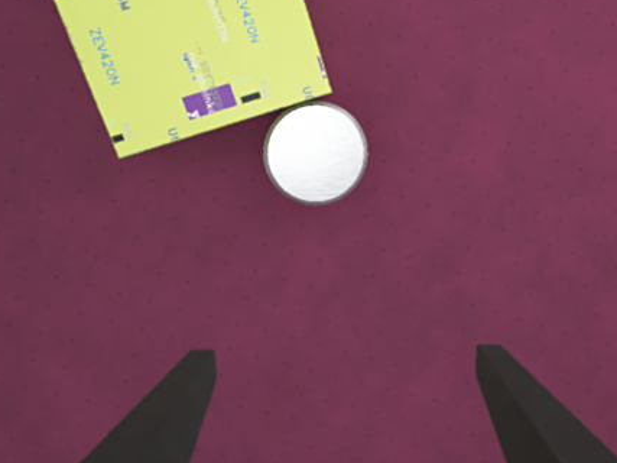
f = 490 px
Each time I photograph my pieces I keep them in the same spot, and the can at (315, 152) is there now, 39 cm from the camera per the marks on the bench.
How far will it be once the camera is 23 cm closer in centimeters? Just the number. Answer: 16
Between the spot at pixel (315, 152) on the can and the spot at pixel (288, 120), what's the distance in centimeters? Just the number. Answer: 3.3
